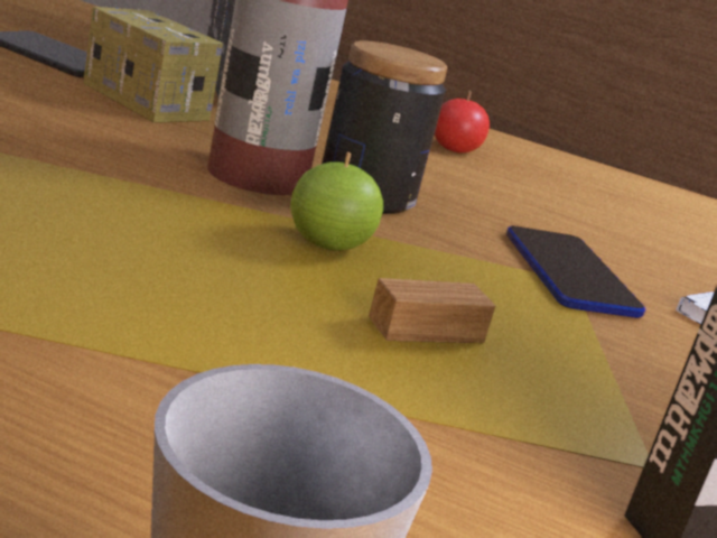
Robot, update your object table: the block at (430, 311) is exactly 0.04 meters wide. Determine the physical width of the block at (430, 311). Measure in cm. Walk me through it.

Physical span ≈ 4.0 cm, as given
Answer: 4.0 cm
